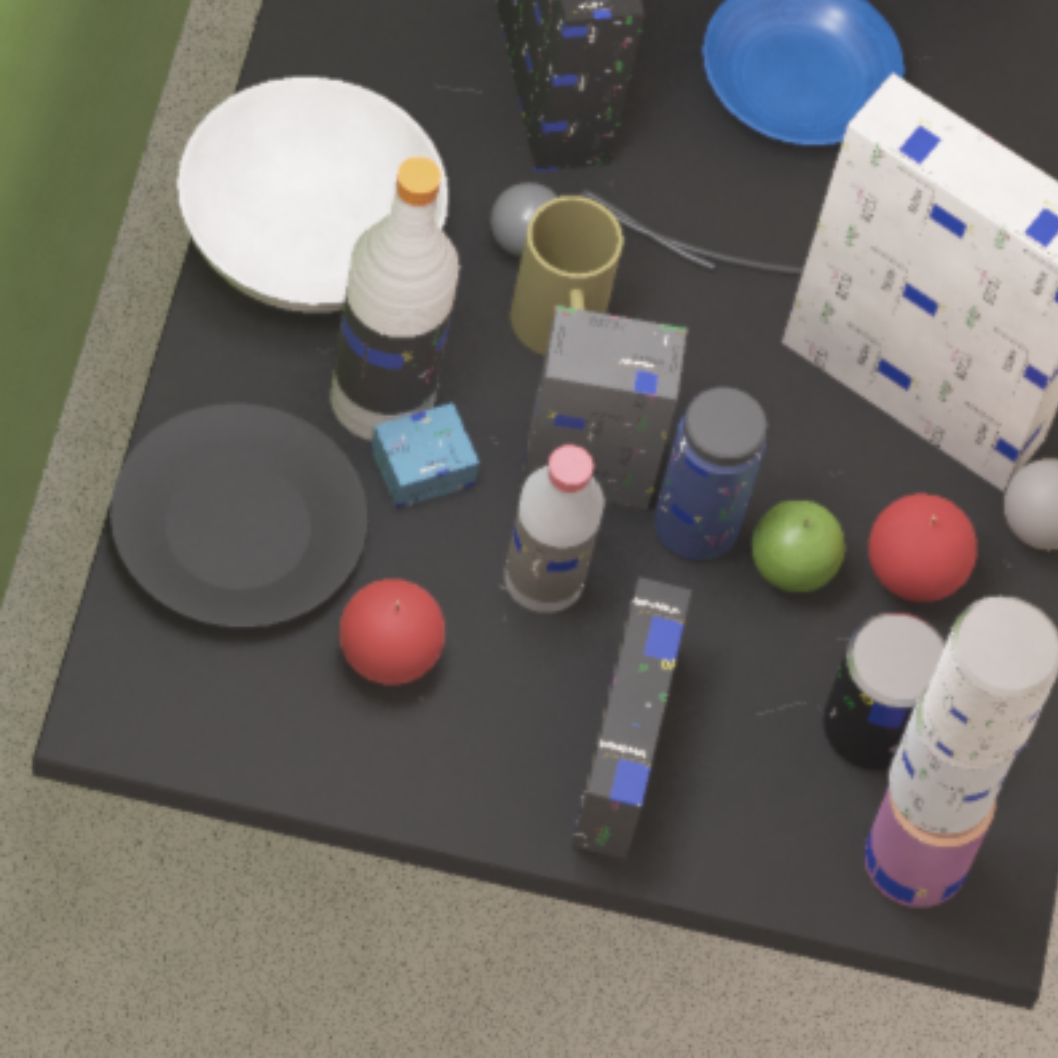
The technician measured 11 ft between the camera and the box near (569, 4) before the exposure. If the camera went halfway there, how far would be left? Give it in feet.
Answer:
5.5
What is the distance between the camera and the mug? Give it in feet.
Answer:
11.3
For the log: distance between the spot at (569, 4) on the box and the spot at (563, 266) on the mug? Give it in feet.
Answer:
0.7
